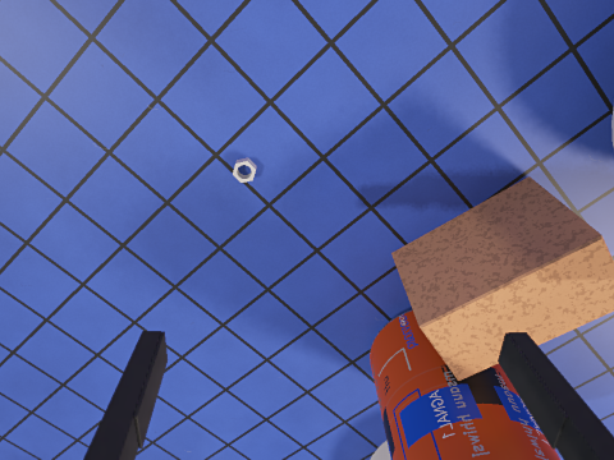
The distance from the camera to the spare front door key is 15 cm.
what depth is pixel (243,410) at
Approx. 29.4 cm.
